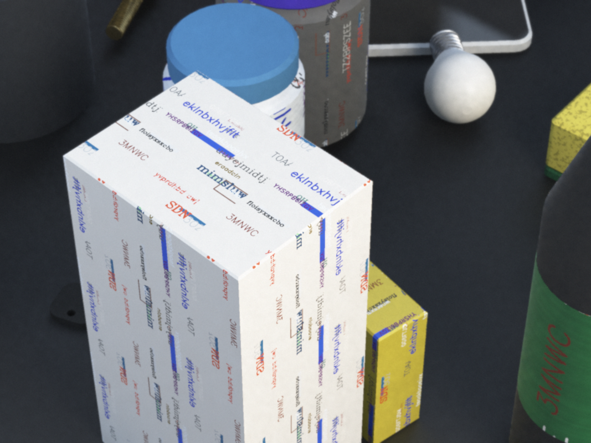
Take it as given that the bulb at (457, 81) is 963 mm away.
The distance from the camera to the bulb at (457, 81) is 963 mm.
